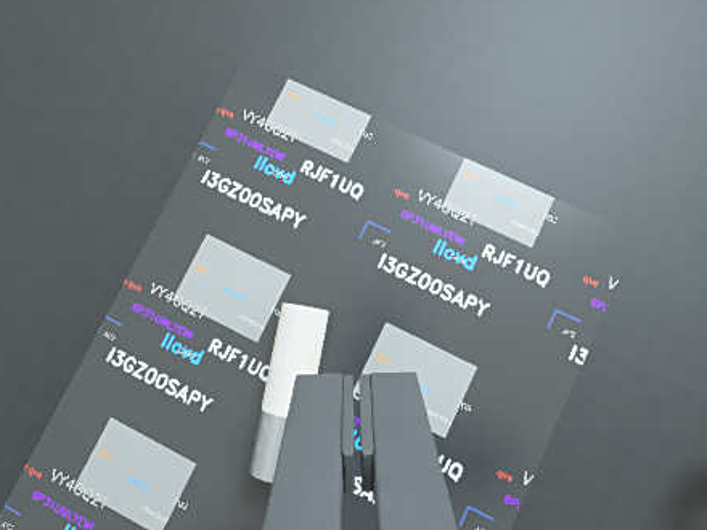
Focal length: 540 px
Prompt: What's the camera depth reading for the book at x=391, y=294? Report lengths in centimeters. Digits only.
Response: 17.2

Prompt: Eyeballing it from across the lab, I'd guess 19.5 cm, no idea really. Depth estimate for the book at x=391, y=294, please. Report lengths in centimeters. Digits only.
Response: 17.2

